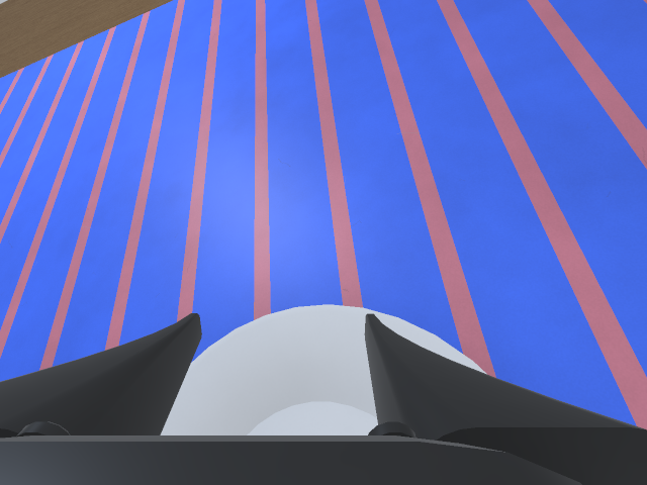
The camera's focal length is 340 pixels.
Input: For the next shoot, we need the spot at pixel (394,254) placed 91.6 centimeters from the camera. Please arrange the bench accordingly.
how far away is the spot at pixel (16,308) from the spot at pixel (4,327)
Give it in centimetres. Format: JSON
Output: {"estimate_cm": 1.3}
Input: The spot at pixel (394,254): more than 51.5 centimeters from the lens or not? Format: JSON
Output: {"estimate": false}
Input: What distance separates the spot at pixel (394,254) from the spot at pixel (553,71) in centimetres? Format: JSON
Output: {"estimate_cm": 13}
